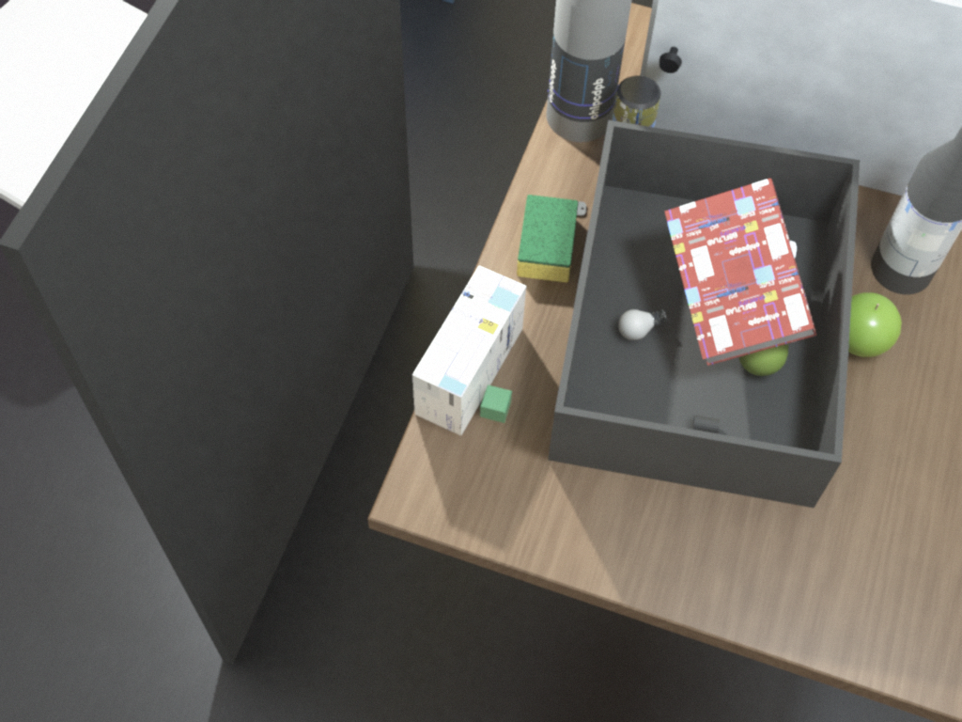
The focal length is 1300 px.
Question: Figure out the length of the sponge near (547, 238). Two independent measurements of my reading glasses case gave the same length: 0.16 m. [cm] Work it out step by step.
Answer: Distance ≈ 159.0 cm
Edges: (542, 278), (552, 198)
Size in pixels = √((552 − 542)² + (278 − 198)²) = 81 px
Real size = distance × size in pixels / focal length = 159.0 × 81 / 1300 = 9.9 cm
